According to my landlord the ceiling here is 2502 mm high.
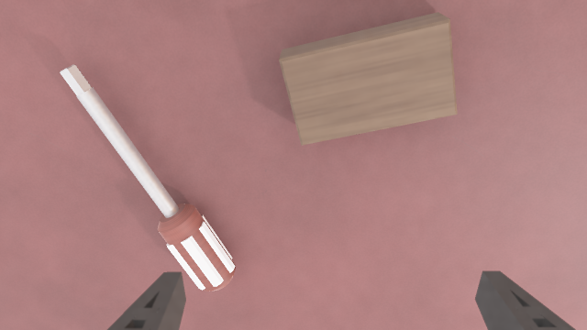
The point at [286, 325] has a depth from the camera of 223 mm.
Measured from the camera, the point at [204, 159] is 179 mm away.
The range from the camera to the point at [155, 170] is 183 mm.
